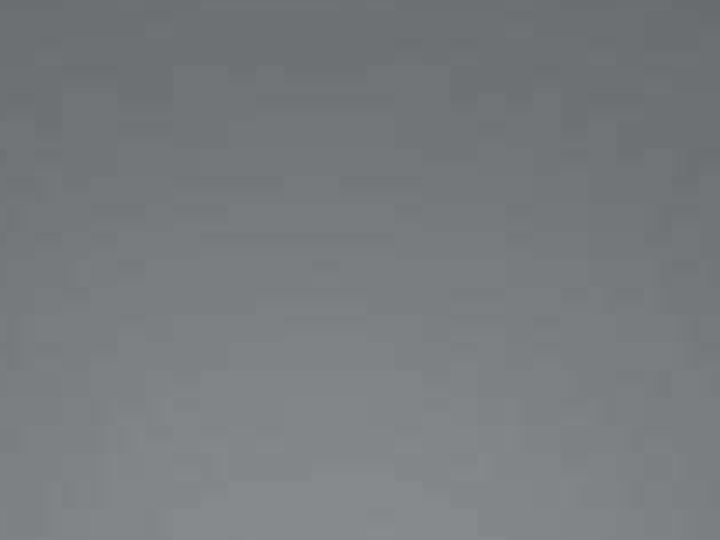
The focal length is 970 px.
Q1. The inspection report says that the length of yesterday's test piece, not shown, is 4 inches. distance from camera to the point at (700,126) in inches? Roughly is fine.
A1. 8

